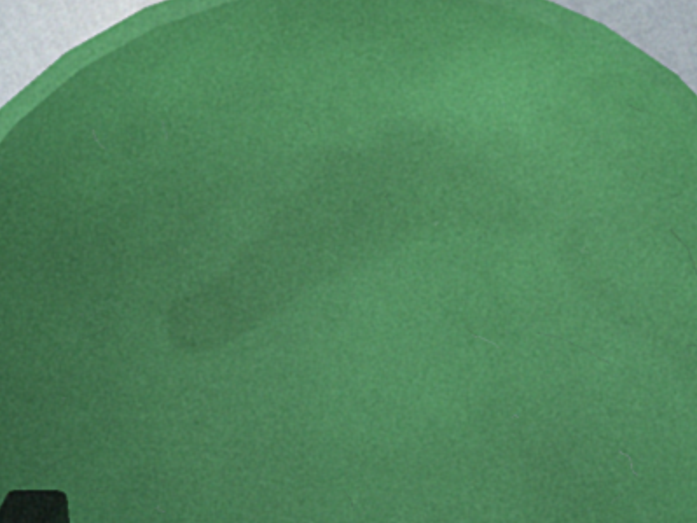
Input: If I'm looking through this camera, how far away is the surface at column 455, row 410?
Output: roughly 204 mm
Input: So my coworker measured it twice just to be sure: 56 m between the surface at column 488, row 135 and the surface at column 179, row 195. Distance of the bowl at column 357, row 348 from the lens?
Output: roughly 199 mm
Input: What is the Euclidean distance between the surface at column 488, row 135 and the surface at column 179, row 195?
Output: That 56 m doesn't fit this picture. I'd estimate 56 mm.
